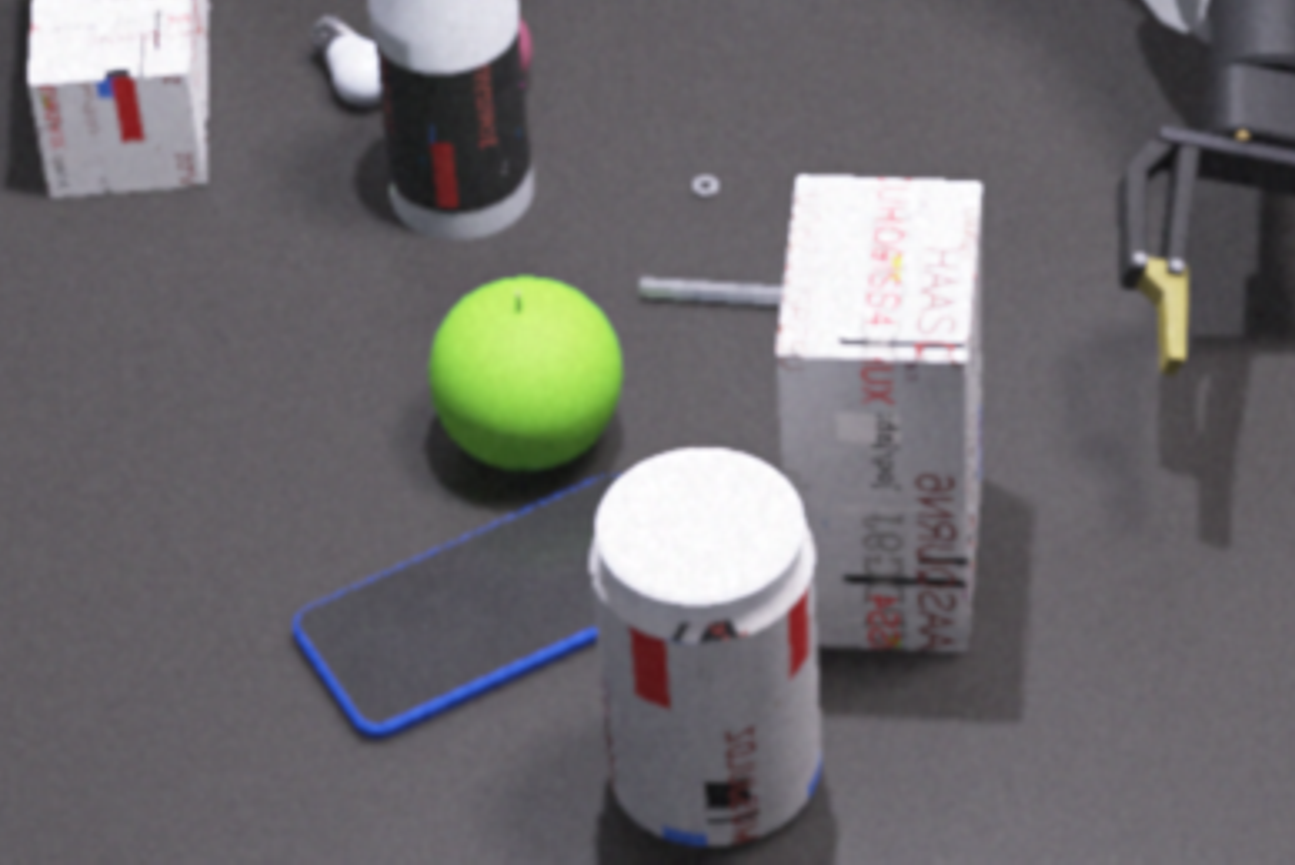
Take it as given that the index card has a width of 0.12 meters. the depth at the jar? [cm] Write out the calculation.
True size: about 7.9 cm
Edge pixels: (598, 652), (811, 643)
Size in pixels = sqrt((811 - 598)^2 + (652 - 643)^2) = 213 px
Focal length: about 4820 px
Depth = focal length * true size / size in pixels = 4820 * 7.9 / 213 = 178.8 cm
